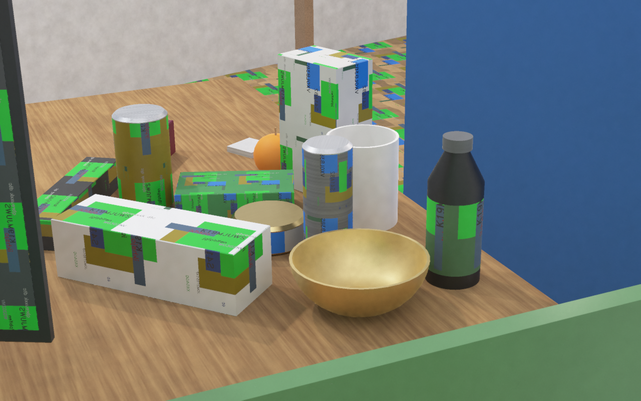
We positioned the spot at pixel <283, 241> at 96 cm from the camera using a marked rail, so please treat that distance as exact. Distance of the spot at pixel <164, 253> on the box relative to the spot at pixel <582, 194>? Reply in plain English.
Taking depth into account, the spot at pixel <164, 253> on the box and the spot at pixel <582, 194> are 63.9 cm apart.
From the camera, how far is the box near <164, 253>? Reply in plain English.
Along the camera's viewing axis, the box near <164, 253> is 86.7 cm out.
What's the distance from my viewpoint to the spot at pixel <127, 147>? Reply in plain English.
The spot at pixel <127, 147> has a depth from the camera of 103.2 cm.
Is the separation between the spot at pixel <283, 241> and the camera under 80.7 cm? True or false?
False.
